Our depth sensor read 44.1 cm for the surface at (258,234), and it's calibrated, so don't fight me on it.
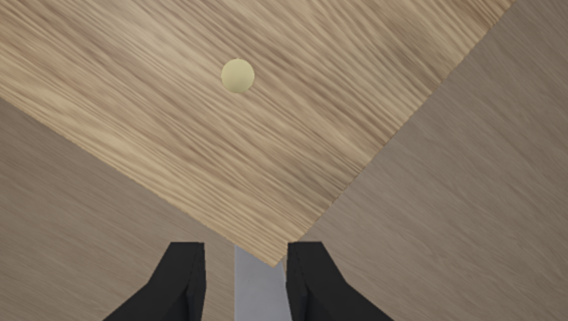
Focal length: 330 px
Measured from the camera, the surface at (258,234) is 44.1 cm away.
